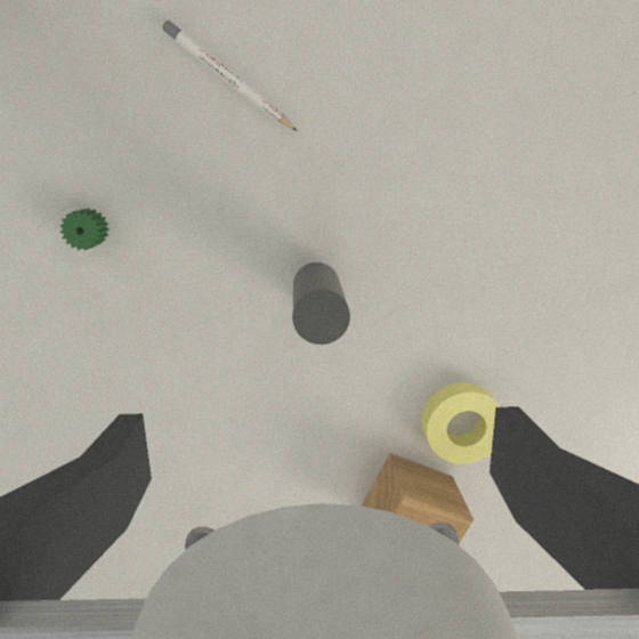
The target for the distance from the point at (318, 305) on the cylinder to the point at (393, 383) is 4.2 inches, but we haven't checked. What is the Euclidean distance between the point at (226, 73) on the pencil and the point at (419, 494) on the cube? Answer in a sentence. The vector from the point at (226, 73) on the pencil to the point at (419, 494) on the cube has a length of 12.9 inches.
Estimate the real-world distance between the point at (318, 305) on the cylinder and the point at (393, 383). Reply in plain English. Straight-line distance, the point at (318, 305) on the cylinder to the point at (393, 383): 5.5 inches.
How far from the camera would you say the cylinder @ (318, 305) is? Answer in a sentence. The depth of the cylinder @ (318, 305) is 12.7 inches.
